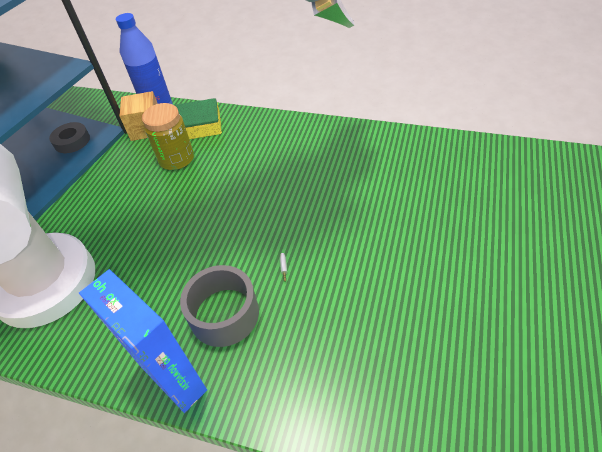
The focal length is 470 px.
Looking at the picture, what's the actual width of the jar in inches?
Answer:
I'd say 2.4 inches.
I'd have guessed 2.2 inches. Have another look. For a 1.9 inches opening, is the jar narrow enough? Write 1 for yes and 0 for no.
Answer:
0
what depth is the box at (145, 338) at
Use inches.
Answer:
It's about 16.4 inches away.
